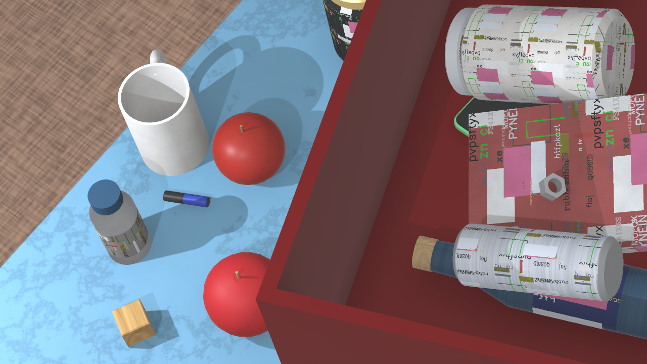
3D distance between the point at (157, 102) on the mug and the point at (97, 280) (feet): 0.6
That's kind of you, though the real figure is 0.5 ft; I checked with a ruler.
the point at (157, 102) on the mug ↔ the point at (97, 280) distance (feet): 0.5
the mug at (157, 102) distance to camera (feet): 4.9
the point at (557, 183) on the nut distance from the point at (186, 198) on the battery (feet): 1
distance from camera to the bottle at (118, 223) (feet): 4.6
